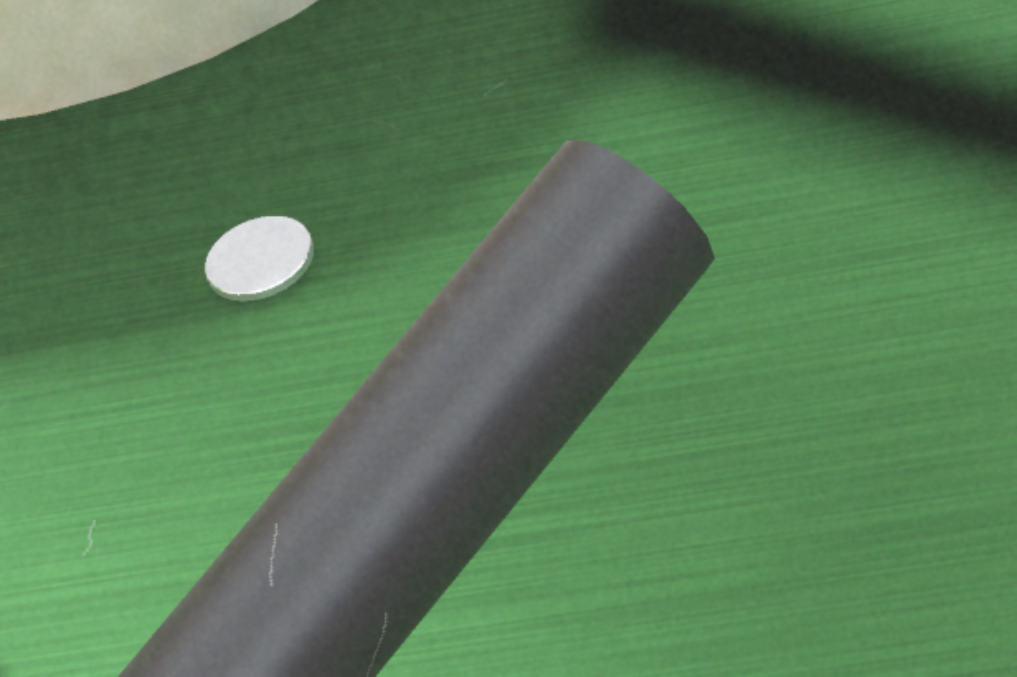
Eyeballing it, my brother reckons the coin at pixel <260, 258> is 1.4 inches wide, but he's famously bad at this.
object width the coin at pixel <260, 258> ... 0.7 inches
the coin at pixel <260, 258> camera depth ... 23.3 inches
